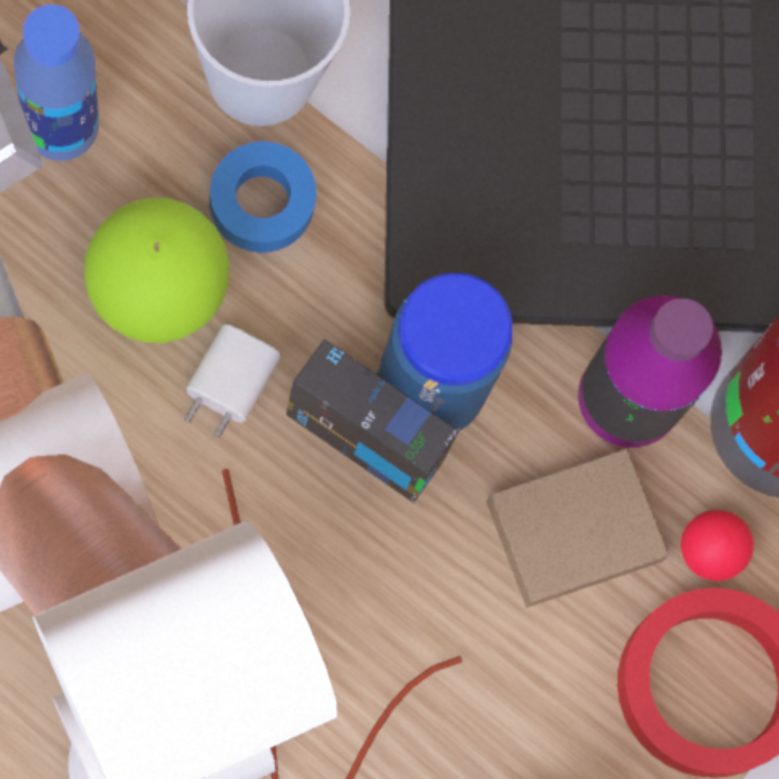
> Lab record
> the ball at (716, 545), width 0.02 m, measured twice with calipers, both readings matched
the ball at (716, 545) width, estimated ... 0.02 m
